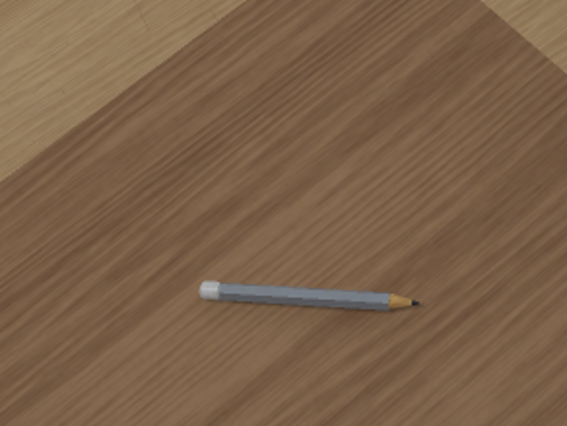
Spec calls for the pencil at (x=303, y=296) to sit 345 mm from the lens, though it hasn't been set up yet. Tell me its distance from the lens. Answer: 354 mm
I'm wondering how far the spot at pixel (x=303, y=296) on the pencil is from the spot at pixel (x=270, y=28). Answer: 132 mm
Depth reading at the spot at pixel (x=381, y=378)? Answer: 340 mm
